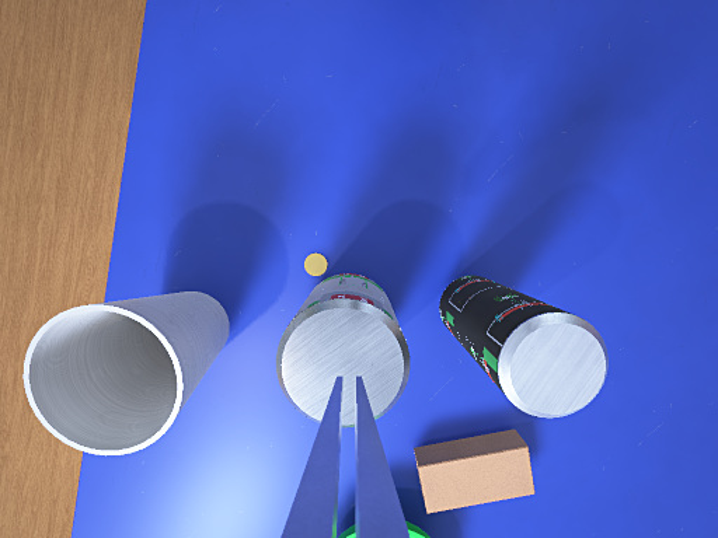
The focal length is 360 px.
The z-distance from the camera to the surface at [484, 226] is 29.3 cm.
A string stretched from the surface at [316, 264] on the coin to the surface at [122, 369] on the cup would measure 15.8 cm.
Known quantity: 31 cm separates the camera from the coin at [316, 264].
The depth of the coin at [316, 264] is 31 cm.
